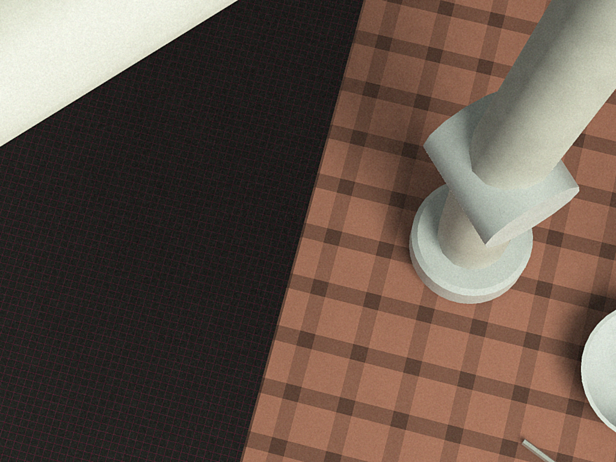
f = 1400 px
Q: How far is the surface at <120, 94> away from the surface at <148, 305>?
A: Around 31.7 cm.
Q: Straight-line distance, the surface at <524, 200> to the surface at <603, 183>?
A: It comes to 25.7 cm.
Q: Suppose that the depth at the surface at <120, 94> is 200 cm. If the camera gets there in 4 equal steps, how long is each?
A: It works out to 50 cm.
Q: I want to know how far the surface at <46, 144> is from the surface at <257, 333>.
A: It comes to 40.7 cm.
